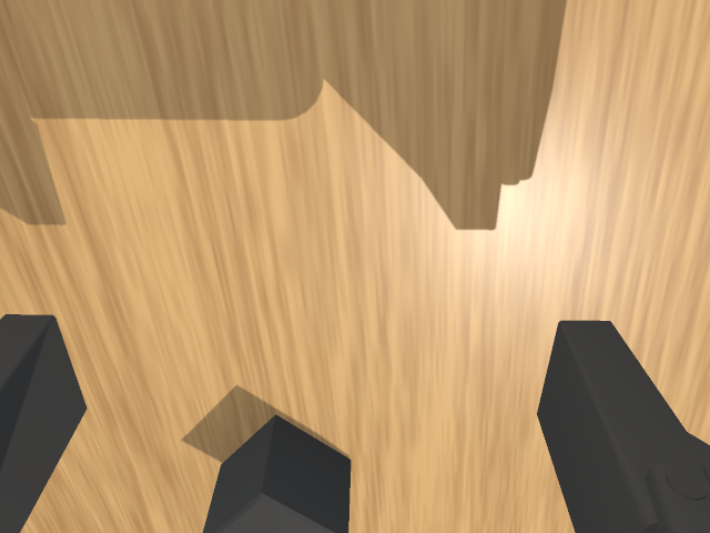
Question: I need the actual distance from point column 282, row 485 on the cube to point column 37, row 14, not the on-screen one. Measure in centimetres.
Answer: It comes to 12.2cm.

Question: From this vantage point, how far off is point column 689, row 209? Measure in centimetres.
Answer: Looks like 13.7cm.

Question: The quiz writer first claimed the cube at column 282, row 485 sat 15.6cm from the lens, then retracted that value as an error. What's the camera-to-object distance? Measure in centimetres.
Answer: Roughly 15.5cm from the viewpoint.

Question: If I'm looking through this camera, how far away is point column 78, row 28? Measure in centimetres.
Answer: I'd say 11.9cm.

